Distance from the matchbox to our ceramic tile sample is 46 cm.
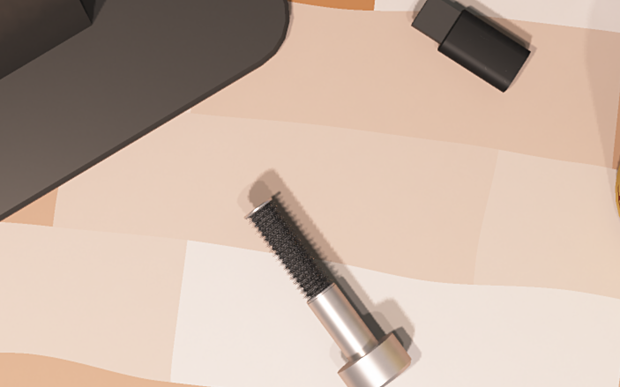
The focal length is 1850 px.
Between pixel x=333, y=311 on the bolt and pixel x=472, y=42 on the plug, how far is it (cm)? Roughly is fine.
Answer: 14
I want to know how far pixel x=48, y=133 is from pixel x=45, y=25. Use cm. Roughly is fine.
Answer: 8
